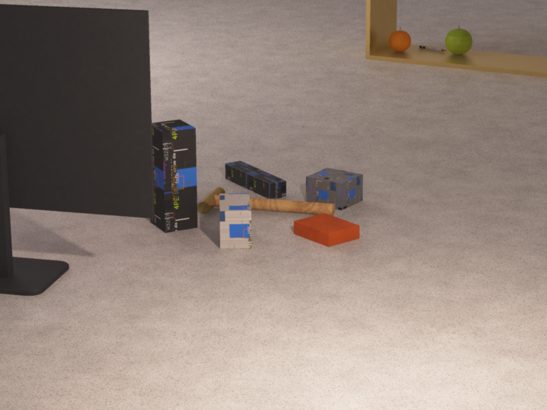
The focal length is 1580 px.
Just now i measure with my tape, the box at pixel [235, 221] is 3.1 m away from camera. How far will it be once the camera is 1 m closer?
It works out to 2.1 m.
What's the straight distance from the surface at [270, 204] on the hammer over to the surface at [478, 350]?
It comes to 0.83 m.
